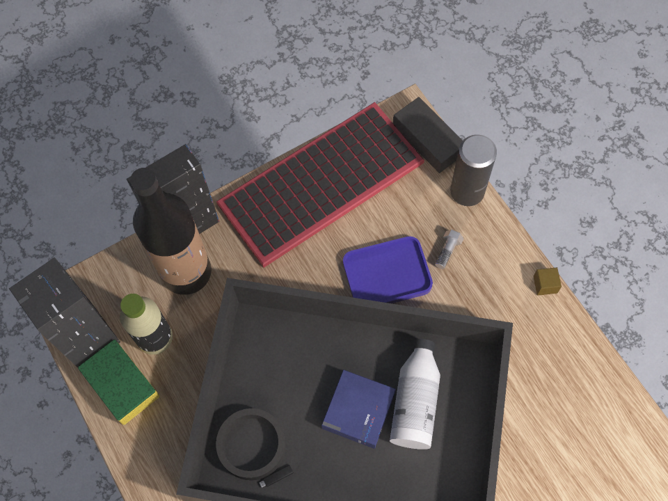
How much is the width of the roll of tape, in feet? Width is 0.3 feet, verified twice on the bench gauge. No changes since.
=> 0.3
